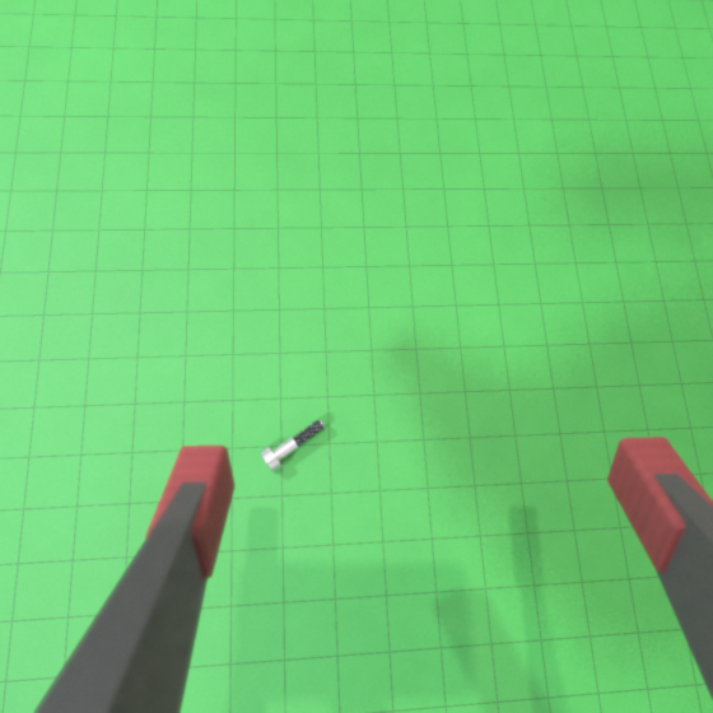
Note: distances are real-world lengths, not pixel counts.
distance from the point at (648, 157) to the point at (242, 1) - 0.165 m.
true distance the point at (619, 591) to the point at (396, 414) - 0.084 m.
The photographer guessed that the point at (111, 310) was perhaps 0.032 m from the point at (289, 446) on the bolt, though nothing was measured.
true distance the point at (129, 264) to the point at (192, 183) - 0.035 m.
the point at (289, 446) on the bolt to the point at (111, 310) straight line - 0.073 m.
